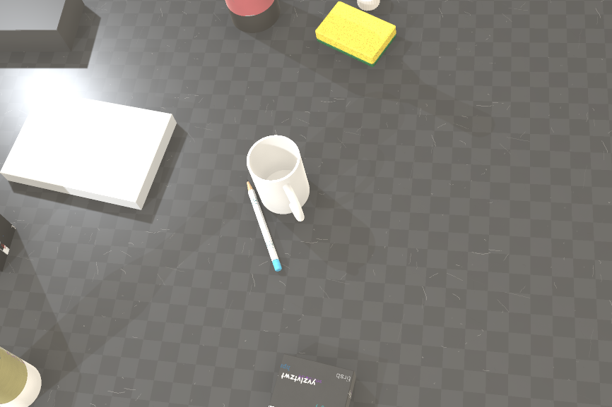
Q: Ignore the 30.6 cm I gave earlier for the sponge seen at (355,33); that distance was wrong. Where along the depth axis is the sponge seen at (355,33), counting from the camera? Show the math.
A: Actual span: about 10.3 cm
Endpoints: (324, 18), (387, 47)
Apparent span = sqrt((387 - 324)^2 + (47 - 18)^2) = 69 px
Focal length: about 800 px
Depth = focal length * actual span / apparent span = 800 * 10.3 / 69 = 119.4 cm
